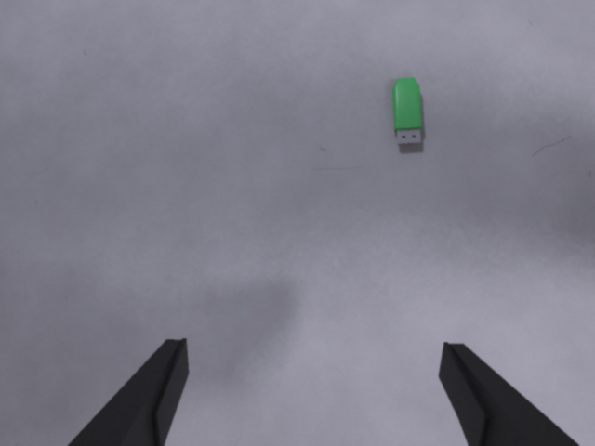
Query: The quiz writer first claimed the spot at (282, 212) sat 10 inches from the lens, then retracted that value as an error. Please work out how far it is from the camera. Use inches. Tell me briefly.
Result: Roughly 10.9 inches from the viewpoint.
